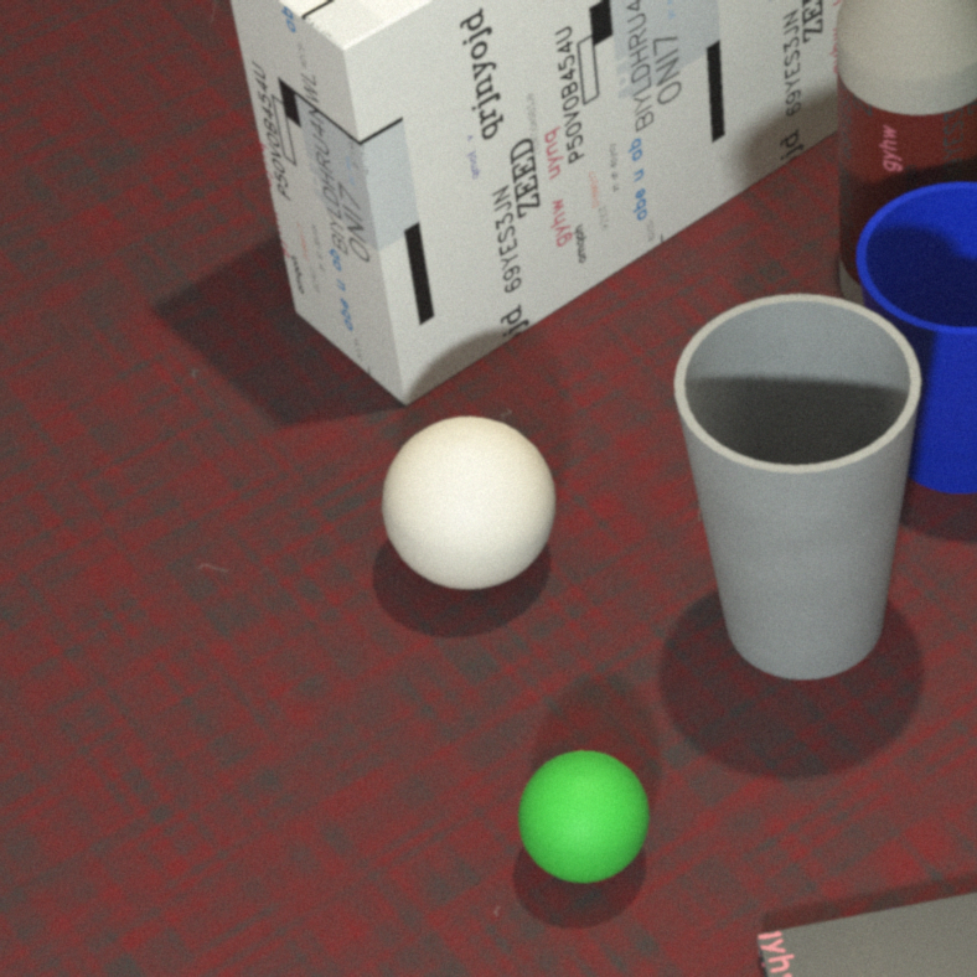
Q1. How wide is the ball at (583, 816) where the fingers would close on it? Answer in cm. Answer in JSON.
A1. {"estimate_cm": 3.9}

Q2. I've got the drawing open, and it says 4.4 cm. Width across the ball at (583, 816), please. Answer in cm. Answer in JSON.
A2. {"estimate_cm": 4.4}

